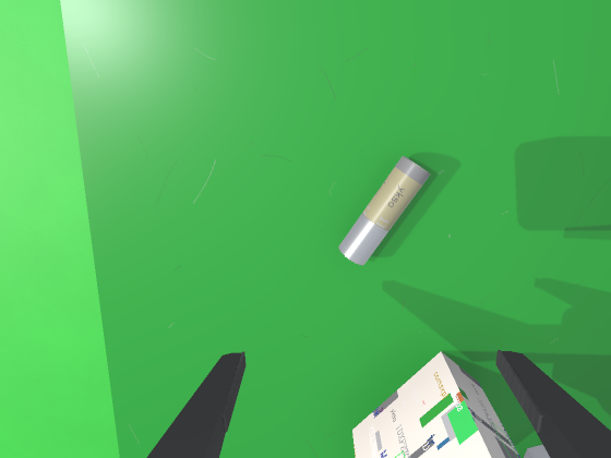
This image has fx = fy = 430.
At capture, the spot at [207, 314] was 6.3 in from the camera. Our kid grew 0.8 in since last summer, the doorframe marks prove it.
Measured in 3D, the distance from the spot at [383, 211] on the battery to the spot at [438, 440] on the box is 2.9 in.
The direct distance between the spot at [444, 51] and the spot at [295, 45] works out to 1.8 in.
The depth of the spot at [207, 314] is 6.3 in.
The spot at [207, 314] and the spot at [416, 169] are 3.6 in apart.
